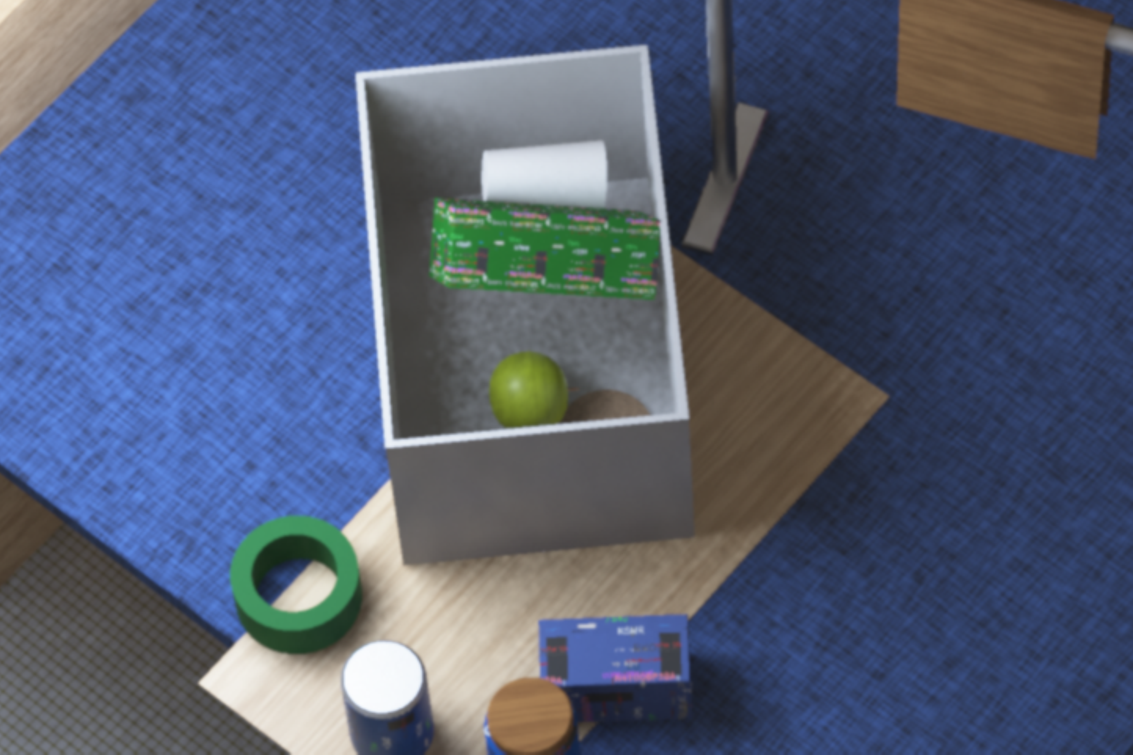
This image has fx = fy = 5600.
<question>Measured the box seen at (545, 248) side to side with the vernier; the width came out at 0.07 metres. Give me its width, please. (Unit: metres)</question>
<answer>0.07 metres</answer>
